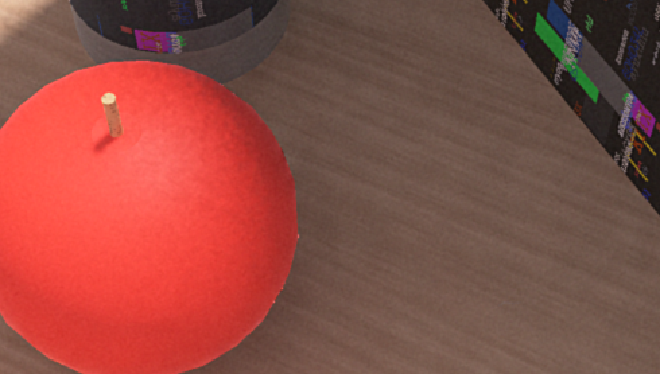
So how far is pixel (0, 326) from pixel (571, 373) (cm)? 13
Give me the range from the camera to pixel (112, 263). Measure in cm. 24
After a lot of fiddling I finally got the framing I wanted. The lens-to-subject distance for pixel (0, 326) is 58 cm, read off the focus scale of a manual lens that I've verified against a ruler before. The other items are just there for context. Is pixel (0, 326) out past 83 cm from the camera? no
